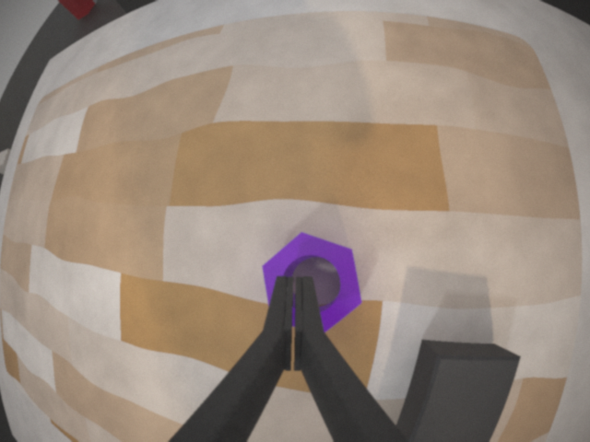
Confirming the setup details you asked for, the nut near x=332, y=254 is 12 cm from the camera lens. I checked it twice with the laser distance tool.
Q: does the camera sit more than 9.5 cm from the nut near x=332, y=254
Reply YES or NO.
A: YES
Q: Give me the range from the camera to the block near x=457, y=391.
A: 8.9 cm
